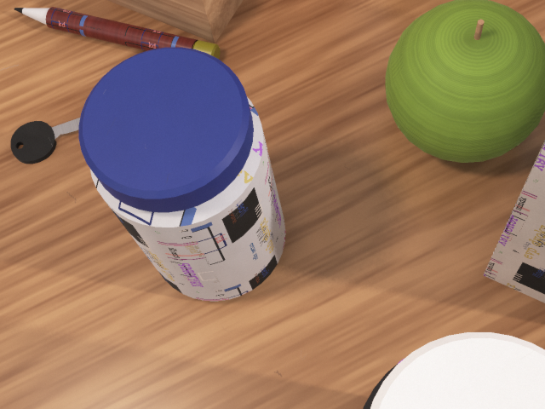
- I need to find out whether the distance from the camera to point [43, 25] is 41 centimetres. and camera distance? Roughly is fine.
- 42 centimetres
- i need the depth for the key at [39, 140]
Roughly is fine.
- 38 centimetres
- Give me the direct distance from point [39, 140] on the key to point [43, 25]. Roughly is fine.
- 7 centimetres
